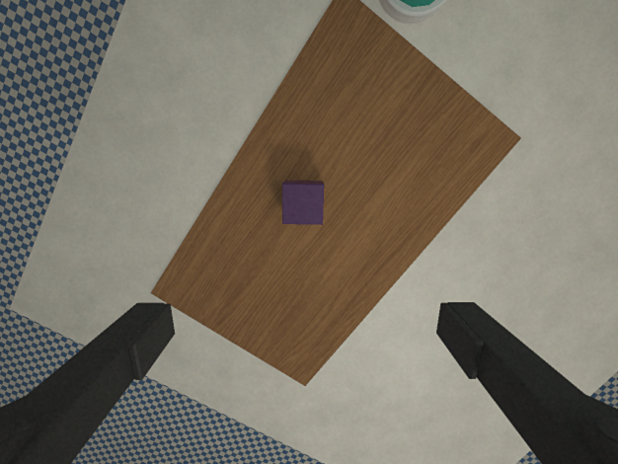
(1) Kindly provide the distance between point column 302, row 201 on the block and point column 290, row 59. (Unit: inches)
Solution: The direct distance between point column 302, row 201 on the block and point column 290, row 59 works out to 7.2 inches.
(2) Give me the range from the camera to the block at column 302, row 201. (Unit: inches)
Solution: The range from the camera to the block at column 302, row 201 is 13.8 inches.
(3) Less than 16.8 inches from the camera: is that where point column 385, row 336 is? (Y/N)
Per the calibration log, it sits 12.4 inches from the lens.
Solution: Y
